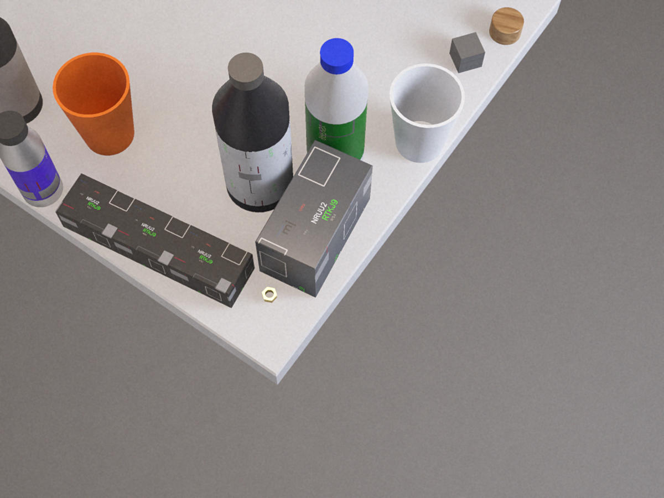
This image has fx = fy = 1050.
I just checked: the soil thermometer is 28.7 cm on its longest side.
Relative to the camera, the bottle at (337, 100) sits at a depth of 95.3 cm.
